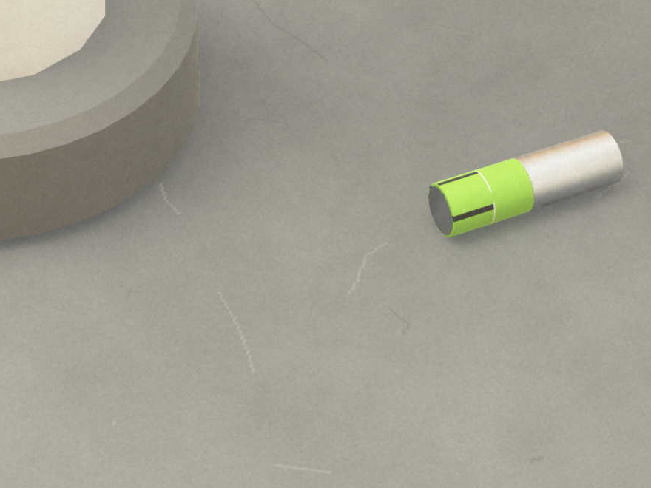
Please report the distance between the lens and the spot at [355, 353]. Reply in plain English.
That's 42.7 cm.
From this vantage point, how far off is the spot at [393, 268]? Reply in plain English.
Roughly 44.7 cm.
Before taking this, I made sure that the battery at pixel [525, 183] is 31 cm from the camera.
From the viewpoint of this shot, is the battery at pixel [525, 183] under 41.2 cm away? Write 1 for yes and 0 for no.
1
